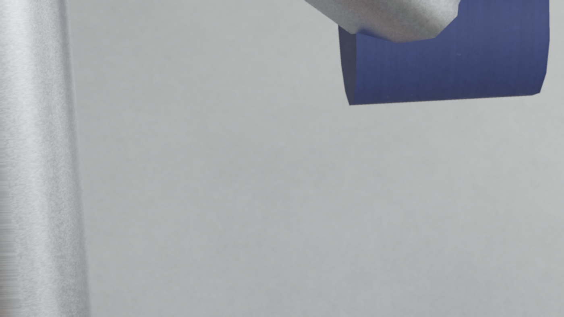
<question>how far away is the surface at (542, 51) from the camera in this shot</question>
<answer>Approximately 0.574 meters.</answer>
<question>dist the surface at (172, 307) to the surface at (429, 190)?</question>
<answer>Approximately 0.139 meters.</answer>
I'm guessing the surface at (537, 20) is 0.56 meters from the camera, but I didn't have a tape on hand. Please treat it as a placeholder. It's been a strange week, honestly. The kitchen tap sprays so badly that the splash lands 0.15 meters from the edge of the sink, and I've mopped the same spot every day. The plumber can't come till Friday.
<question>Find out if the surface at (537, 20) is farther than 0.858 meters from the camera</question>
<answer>No.</answer>
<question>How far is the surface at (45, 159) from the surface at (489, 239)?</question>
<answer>Approximately 0.378 meters.</answer>
